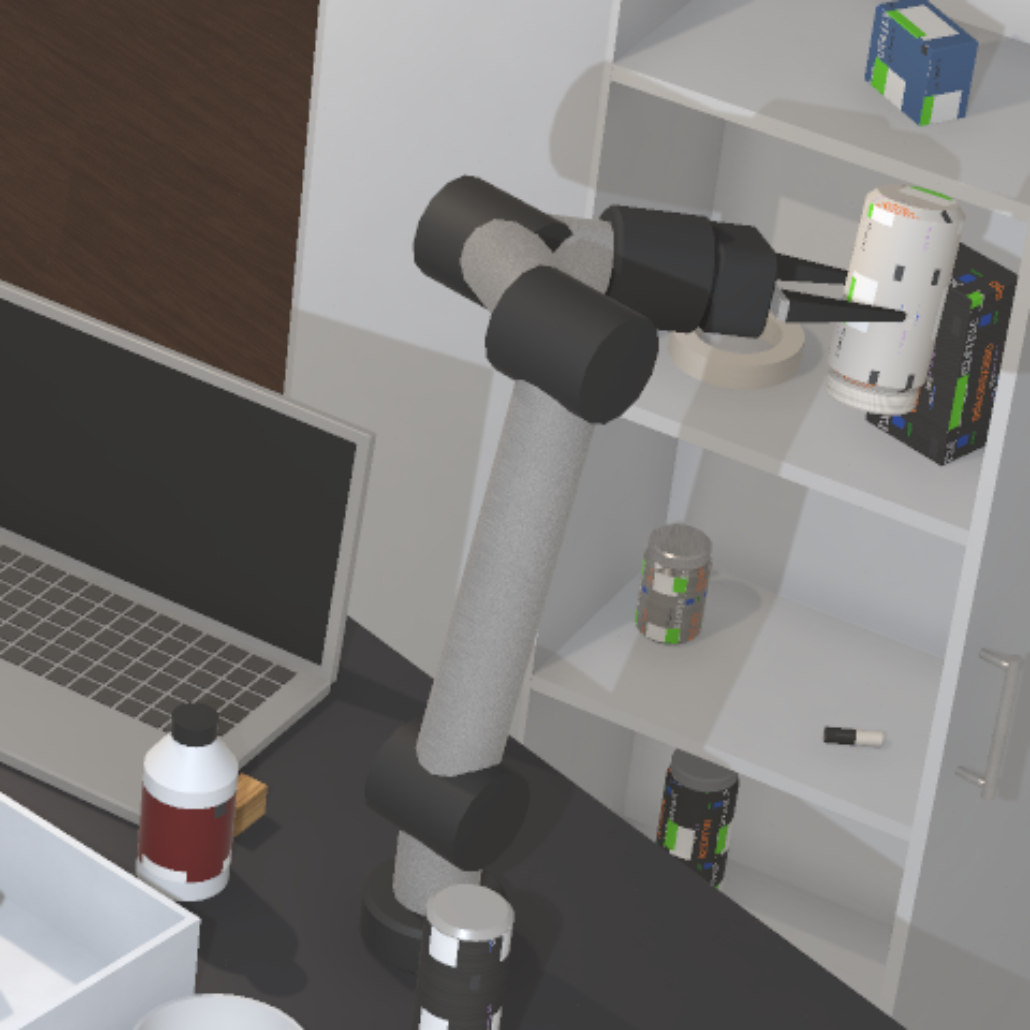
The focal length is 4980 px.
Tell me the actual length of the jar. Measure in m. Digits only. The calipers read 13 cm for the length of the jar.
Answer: 0.13
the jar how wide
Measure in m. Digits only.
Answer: 0.06
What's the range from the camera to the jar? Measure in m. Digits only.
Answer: 2.84
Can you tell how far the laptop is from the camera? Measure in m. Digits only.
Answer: 3.09
